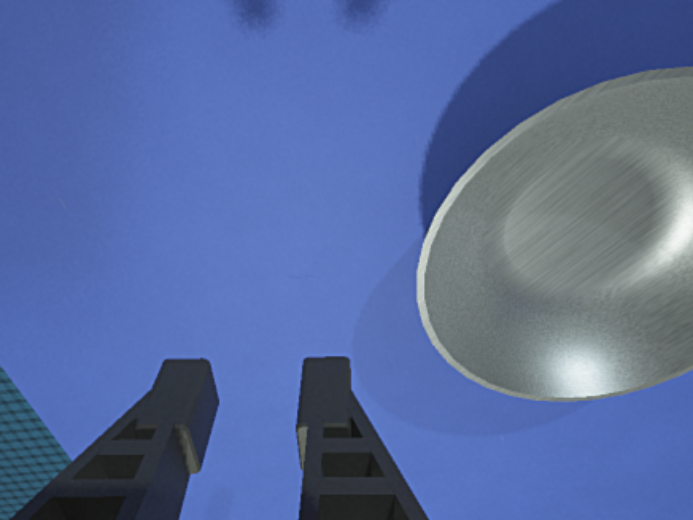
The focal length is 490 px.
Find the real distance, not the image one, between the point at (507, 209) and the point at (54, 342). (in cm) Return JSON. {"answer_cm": 23.7}
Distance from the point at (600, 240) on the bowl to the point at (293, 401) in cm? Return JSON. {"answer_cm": 18.5}
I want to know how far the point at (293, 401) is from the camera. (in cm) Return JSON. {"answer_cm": 28.8}
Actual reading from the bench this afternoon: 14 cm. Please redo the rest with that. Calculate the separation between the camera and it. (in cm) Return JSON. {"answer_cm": 14}
